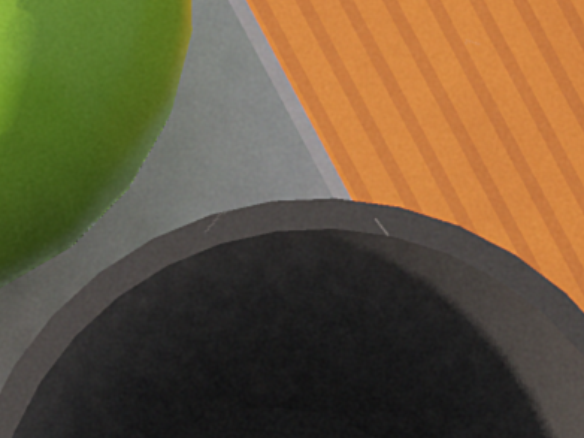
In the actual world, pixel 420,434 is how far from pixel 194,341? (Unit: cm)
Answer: 3.7 centimetres.
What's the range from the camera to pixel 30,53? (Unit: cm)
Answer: 66 centimetres.
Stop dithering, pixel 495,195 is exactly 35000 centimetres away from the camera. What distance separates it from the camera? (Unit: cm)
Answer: Roughly 158.3 centimetres. The 35000 centimetres figure must have the wrong number or unit.
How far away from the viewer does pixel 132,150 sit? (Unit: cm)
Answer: 67.7 centimetres.
